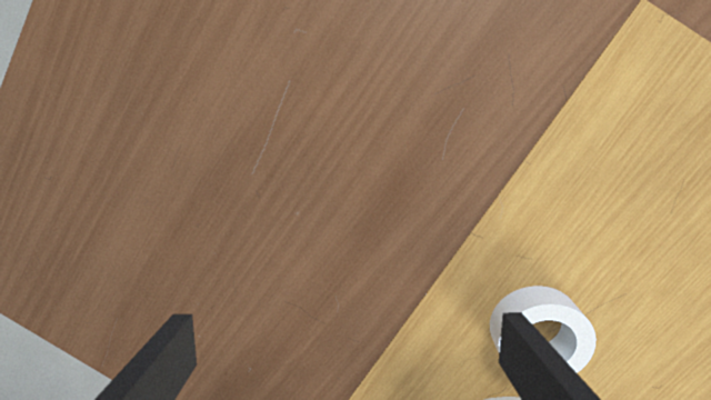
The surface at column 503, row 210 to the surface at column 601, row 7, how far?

105 mm

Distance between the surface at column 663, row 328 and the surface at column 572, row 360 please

62 mm

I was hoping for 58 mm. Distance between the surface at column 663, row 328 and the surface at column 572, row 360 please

62 mm

